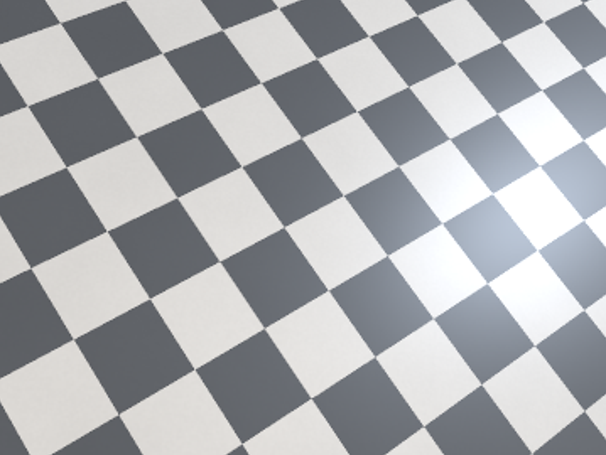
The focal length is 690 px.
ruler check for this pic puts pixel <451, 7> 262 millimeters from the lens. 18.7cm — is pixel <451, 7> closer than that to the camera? No.
